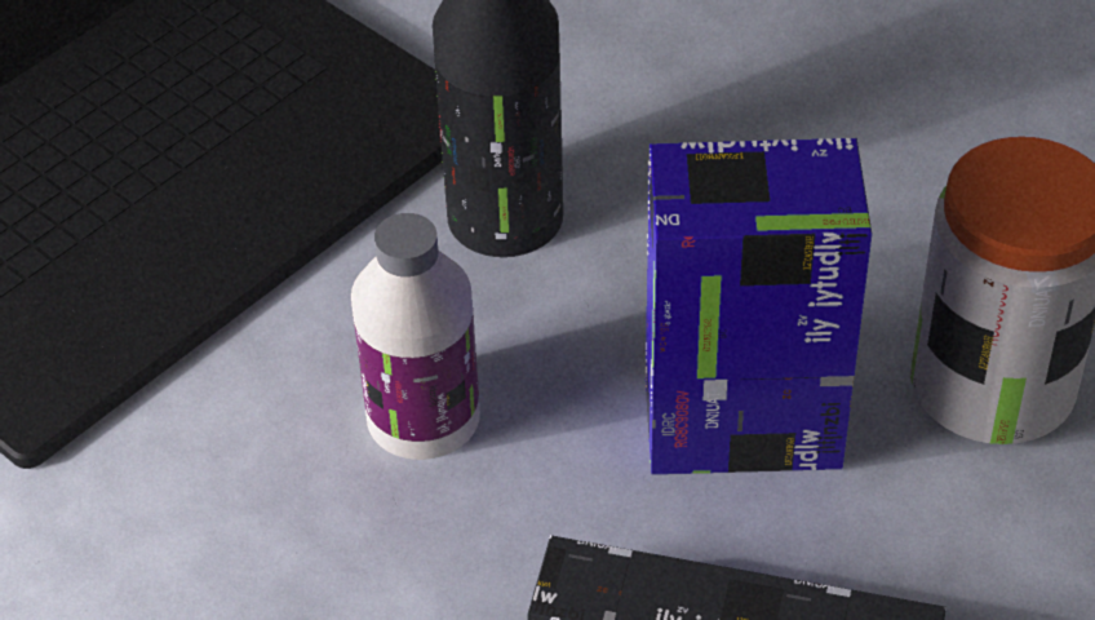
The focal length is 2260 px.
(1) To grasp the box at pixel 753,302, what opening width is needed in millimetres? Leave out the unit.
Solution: 100
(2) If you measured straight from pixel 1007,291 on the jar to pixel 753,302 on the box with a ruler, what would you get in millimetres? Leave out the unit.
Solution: 123
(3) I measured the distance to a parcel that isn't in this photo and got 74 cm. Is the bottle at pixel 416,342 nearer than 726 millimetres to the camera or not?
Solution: no
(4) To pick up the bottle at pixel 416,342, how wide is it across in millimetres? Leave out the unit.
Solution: 58
